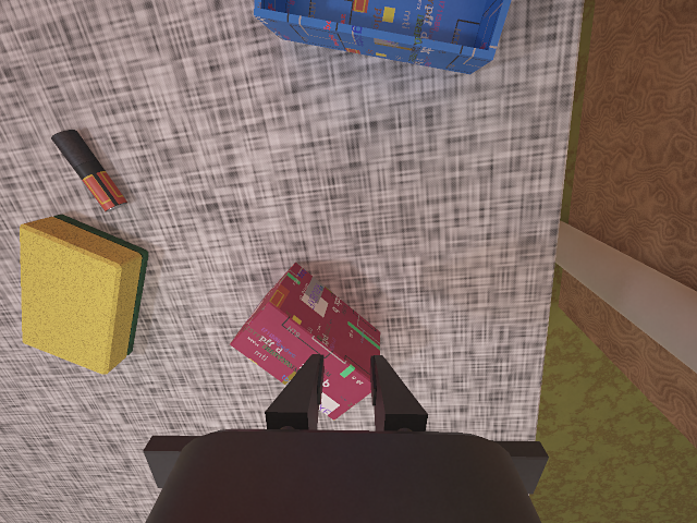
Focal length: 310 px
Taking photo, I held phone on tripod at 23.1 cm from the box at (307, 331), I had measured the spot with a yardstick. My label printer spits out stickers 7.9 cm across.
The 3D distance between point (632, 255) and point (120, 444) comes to 114.3 cm.
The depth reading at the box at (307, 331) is 23.1 cm.
